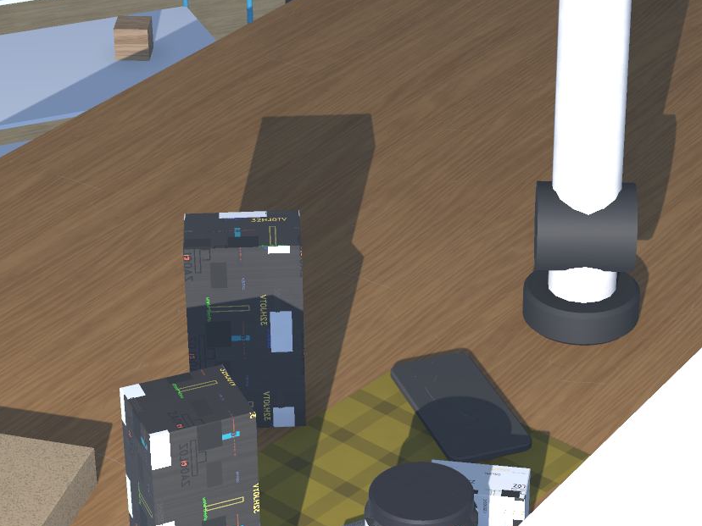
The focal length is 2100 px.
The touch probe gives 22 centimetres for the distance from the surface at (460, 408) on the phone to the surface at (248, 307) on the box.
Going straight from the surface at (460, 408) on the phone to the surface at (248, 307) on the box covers 22 centimetres.
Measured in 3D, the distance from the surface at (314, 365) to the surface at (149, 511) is 47 centimetres.
